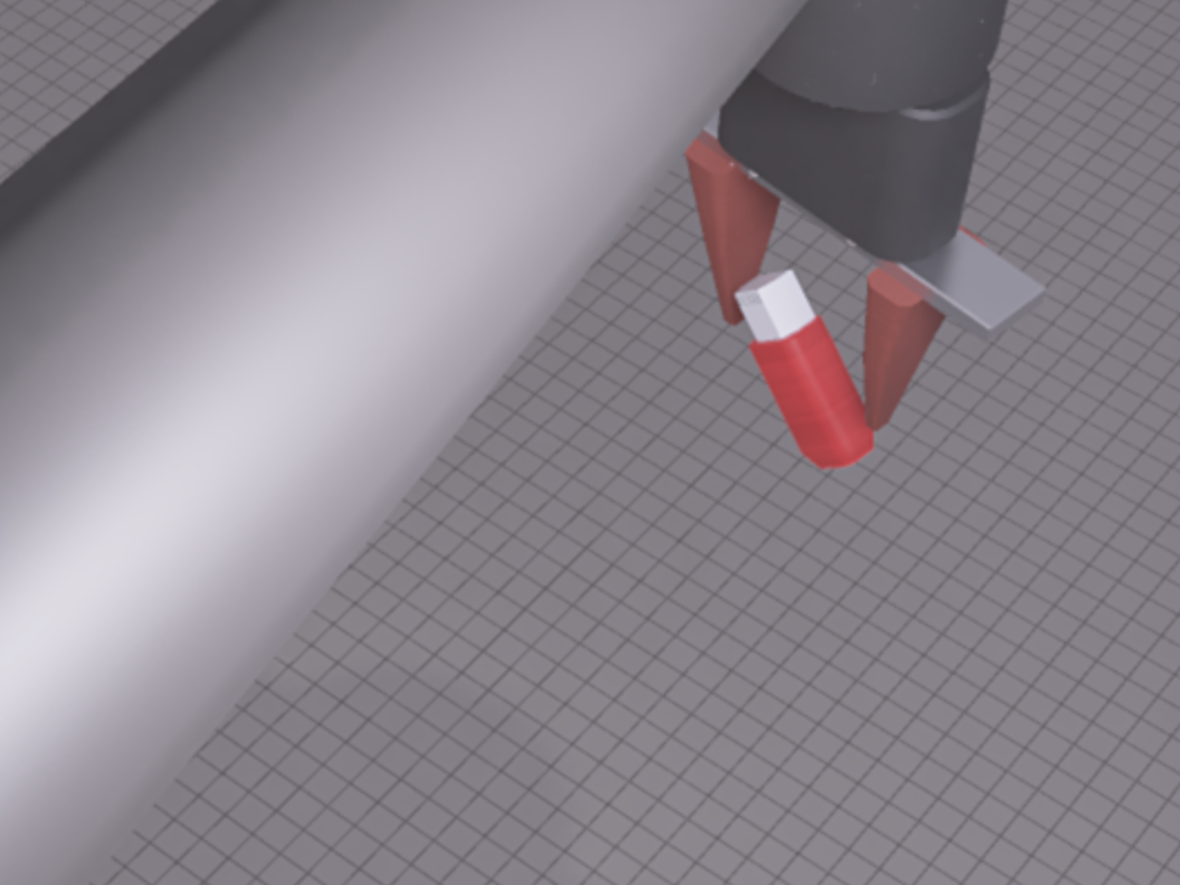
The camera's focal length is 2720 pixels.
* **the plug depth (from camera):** 74.7 centimetres
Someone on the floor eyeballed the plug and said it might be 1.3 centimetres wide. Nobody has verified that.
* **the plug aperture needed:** 2.2 centimetres
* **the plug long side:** 5.8 centimetres
